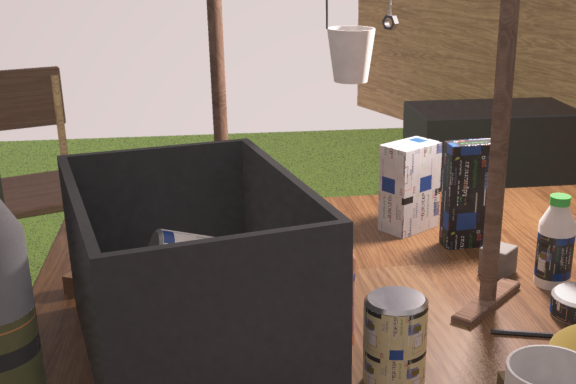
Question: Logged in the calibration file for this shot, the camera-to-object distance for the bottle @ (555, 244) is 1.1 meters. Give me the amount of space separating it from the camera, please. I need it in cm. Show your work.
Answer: Distance from the camera ≈ 110.0 cm (given)
Answer: 110.0 cm
